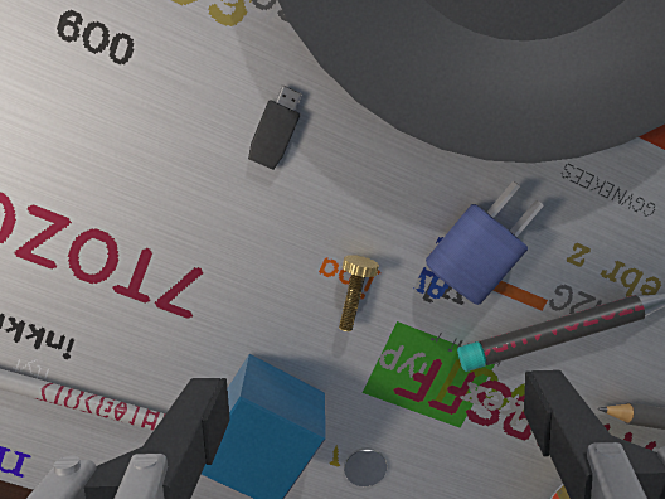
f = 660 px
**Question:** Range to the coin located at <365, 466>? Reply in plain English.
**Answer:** Seen from the camera, the coin located at <365, 466> lies at a depth of 298 mm.

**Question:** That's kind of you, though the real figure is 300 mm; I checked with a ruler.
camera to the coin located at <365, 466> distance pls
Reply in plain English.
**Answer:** The depth of the coin located at <365, 466> is 300 mm.

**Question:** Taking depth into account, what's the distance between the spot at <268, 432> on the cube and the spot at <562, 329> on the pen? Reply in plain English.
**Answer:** The Euclidean distance from the spot at <268, 432> on the cube to the spot at <562, 329> on the pen measures 128 mm.

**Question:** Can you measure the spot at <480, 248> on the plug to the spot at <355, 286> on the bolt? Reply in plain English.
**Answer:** The direct distance between the spot at <480, 248> on the plug and the spot at <355, 286> on the bolt works out to 52 mm.

